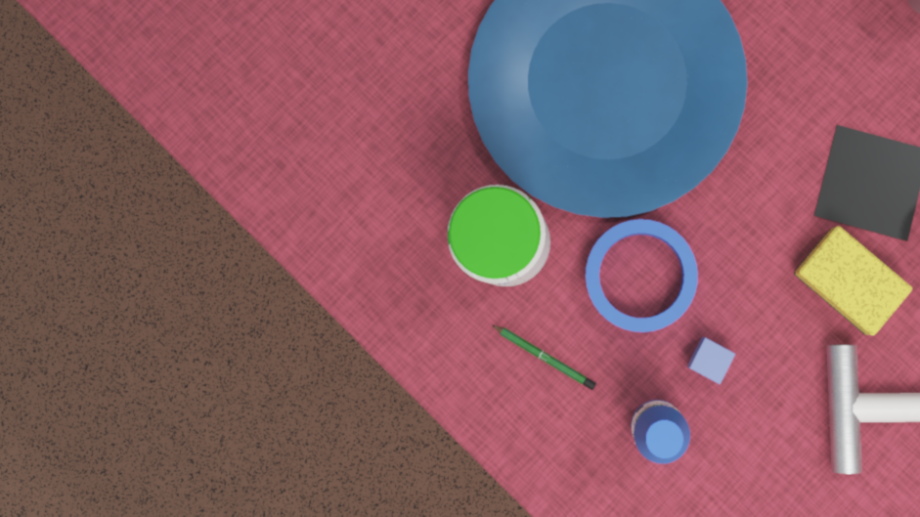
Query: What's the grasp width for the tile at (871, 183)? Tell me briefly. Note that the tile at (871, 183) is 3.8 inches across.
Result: The tile at (871, 183) has a width of 3.8 inches.
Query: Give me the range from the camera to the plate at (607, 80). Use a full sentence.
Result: Measured from the camera, the plate at (607, 80) is 50.5 inches away.
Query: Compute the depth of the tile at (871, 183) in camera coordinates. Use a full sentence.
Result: The z-distance from the camera to the tile at (871, 183) is 49.8 inches.
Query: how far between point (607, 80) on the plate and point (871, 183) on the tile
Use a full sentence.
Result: In the real scene, point (607, 80) on the plate and point (871, 183) on the tile are separated by 11.4 inches, point to point.
